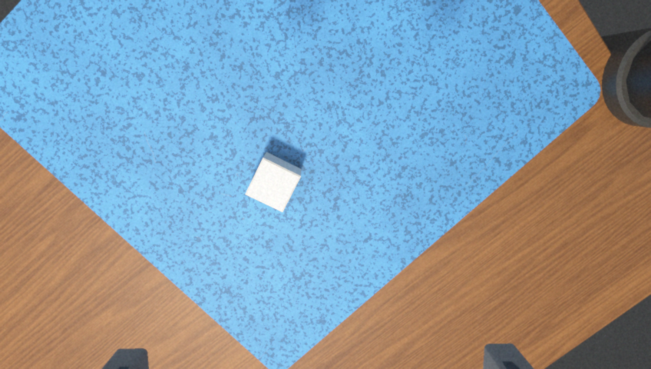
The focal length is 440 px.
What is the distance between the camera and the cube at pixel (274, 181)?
about 37.4 cm

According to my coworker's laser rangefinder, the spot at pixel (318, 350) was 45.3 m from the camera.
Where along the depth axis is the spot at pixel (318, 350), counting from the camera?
That 45.3 m doesn't fit this picture. I'd estimate 45.3 cm.

